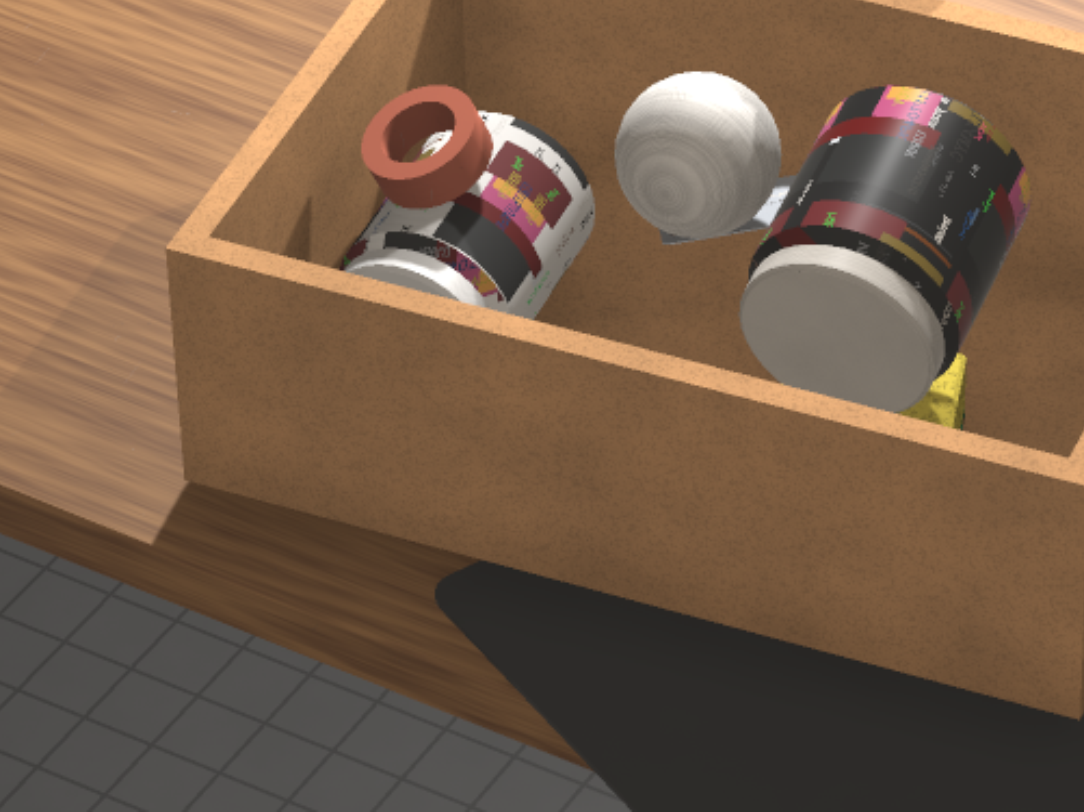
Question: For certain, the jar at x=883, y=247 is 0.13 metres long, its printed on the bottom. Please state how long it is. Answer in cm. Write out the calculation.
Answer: True span ~ 13.0 cm (given)
There's nothing to calculate: the length is 13.0 cm.
